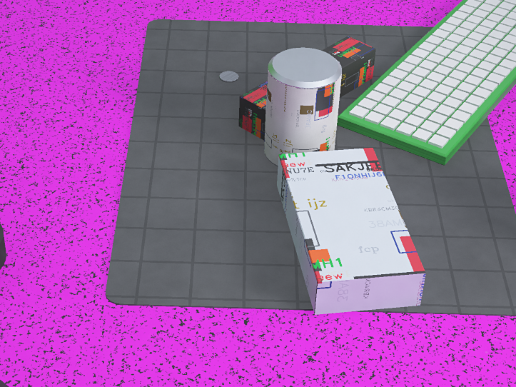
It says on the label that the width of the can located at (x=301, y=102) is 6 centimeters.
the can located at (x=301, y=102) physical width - 6 centimeters
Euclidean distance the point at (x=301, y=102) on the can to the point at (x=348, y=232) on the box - 13 centimeters
